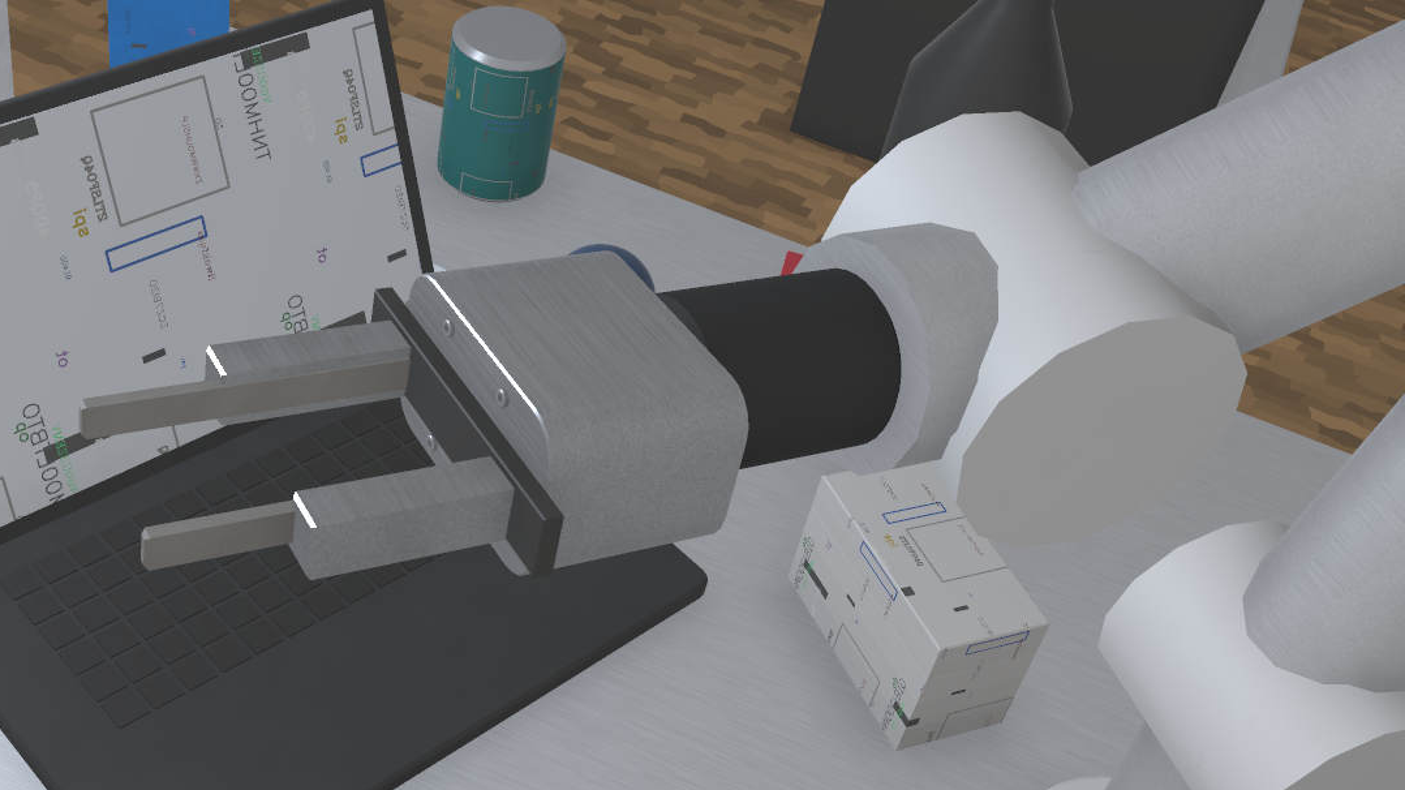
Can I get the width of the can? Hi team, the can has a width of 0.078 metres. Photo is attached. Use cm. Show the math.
Actual size ≈ 7.8 cm (given)
There's nothing to calculate: the width is 7.8 cm.
